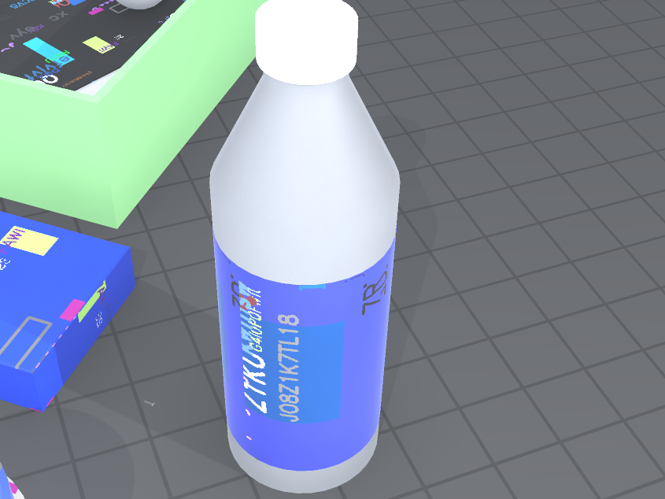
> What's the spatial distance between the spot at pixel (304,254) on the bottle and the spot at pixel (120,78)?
8.1 inches
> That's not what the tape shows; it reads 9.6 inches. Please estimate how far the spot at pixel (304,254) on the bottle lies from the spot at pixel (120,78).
9.6 inches
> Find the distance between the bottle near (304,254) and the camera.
15.1 inches
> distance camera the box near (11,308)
20.8 inches
